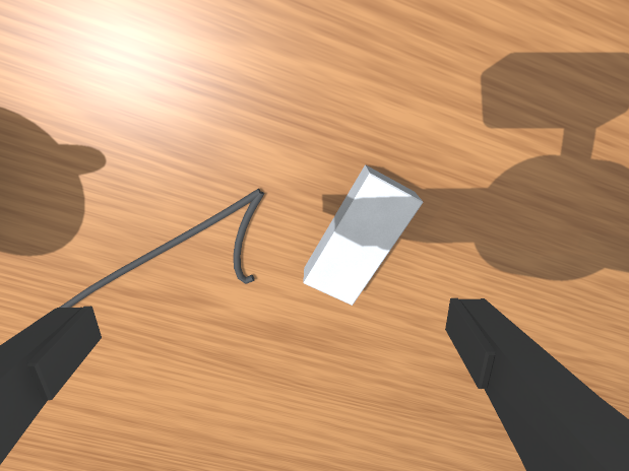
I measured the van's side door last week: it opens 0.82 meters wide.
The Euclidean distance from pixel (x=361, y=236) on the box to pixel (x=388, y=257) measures 0.04 meters.
